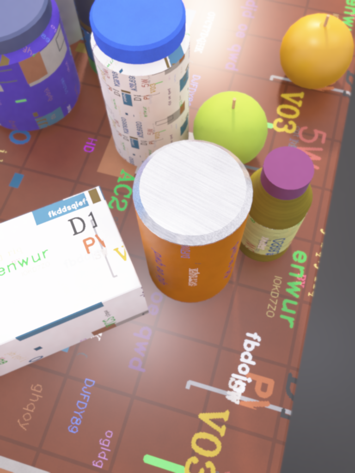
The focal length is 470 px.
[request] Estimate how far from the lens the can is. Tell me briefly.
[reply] About 24.9 cm from the camera.
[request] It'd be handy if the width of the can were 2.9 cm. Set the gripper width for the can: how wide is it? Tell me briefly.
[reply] About 6.5 cm across.
